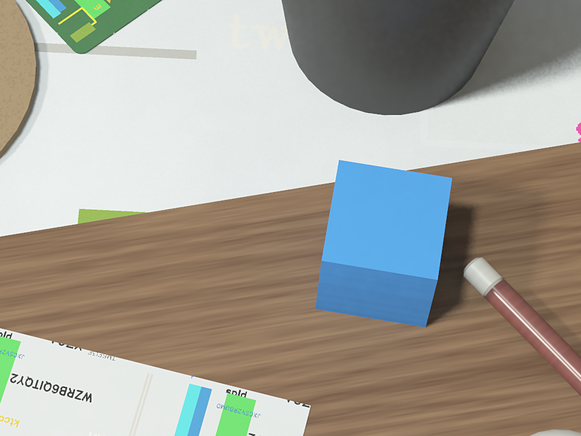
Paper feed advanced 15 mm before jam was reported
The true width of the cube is 32 mm.
